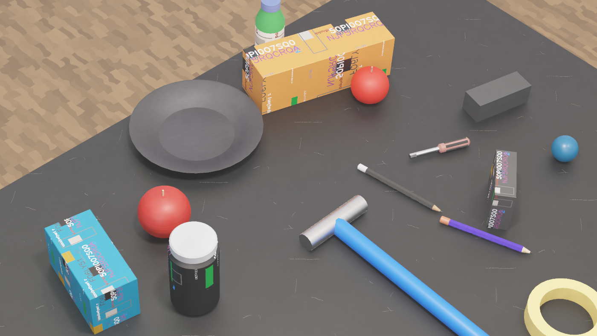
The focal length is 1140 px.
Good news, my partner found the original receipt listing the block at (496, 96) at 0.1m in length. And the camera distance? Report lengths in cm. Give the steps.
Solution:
Real span: about 10.0 cm (your figure)
Edges: (464, 109), (529, 83)
Span in pixels = sqrt((529 - 464)^2 + (109 - 83)^2) = 70 px
Depth = focal length * real span / span in pixels = 1140 * 10.0 / 70 = 162.9 cm
